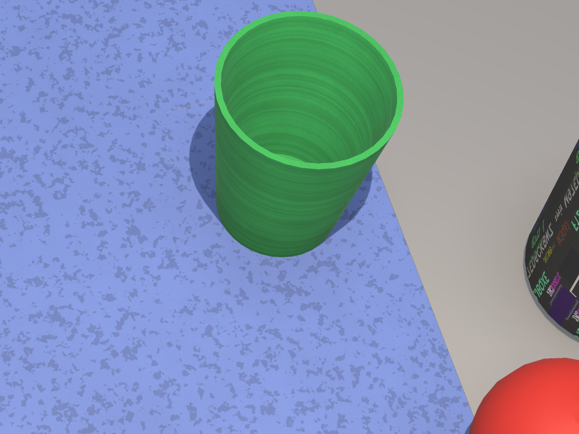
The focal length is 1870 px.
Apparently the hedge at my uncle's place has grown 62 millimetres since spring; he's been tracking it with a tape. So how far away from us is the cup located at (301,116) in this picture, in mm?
914
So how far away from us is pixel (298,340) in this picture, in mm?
889
